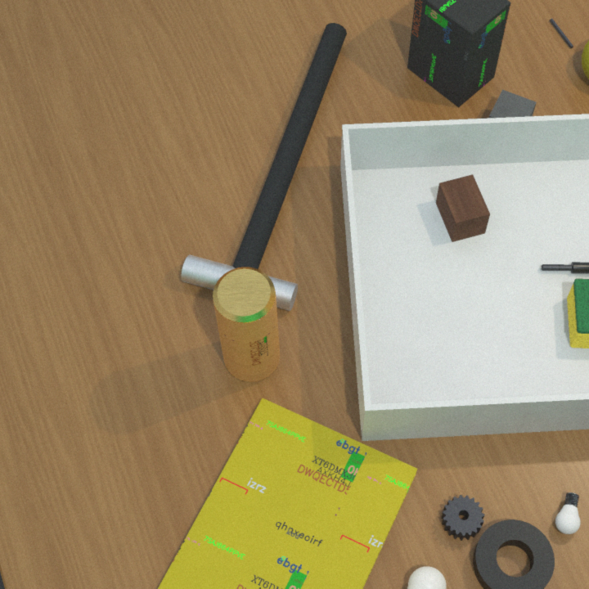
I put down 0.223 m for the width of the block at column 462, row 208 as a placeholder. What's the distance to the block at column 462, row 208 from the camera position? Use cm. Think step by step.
Real span ≈ 4.6 cm
Opposite edges: (441, 216), (483, 199)
Span in pixels = √((483 - 441)² + (216 - 199)²) = 45 px
Focal length ≈ 1110 px
Distance = focal length × real span / span in pixels = 1110 × 4.6 / 45 = 113.5 cm
